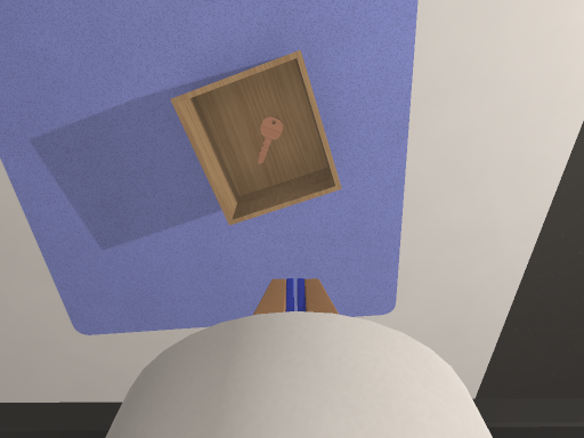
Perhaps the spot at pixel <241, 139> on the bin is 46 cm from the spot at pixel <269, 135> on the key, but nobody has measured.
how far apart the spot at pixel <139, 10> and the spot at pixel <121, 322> 35.4 cm
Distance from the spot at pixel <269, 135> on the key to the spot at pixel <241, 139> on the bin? 2.9 cm
